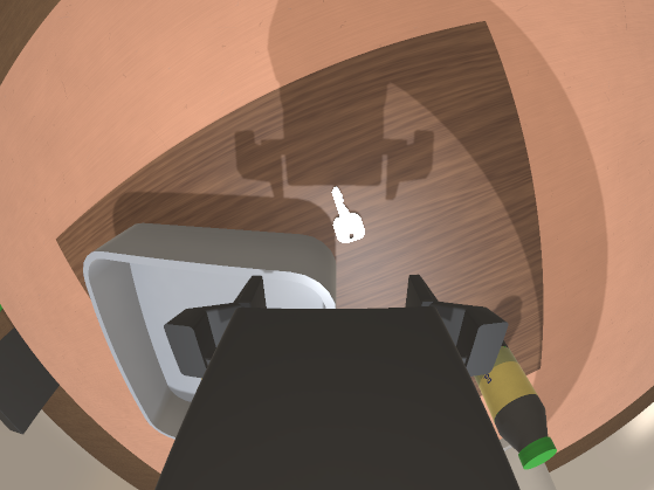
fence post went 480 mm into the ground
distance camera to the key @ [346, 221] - 217 mm
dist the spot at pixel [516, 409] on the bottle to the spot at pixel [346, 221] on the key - 205 mm
